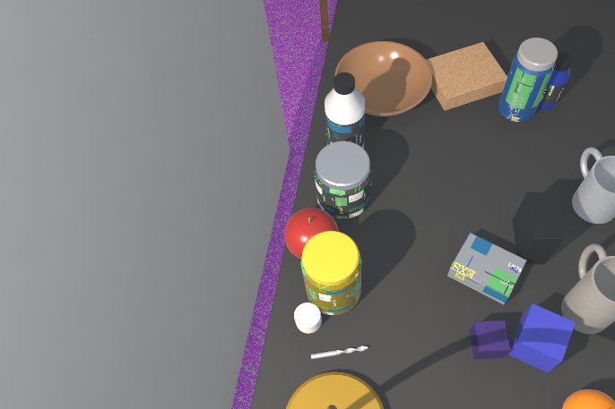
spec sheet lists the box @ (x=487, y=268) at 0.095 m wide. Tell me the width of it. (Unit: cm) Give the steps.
Physical size = 9.5 cm (given)
Answer: 9.5 cm
